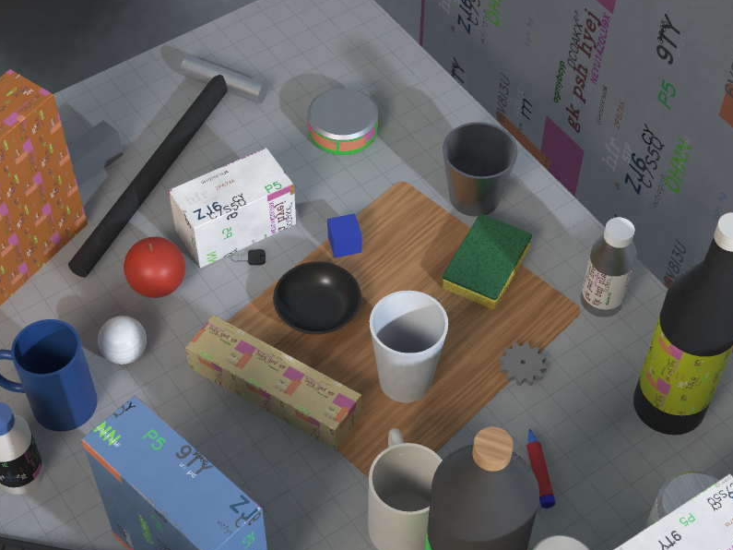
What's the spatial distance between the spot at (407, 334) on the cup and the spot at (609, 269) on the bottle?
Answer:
about 0.22 m
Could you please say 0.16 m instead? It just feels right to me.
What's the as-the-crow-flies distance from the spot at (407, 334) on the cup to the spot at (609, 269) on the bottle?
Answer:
about 0.22 m
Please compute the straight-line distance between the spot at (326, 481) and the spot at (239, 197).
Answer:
about 0.33 m
